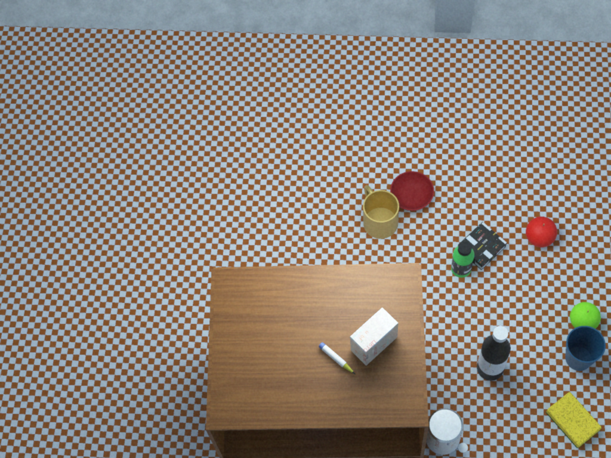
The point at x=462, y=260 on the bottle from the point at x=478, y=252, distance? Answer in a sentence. The straight-line distance between the point at x=462, y=260 on the bottle and the point at x=478, y=252 is 0.3ft.
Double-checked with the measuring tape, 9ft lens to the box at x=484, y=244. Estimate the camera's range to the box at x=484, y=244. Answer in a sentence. The distance from the camera to the box at x=484, y=244 is 9ft.
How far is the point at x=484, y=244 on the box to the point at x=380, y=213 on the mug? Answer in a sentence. Between the point at x=484, y=244 on the box and the point at x=380, y=213 on the mug, the distance is 0.9ft.
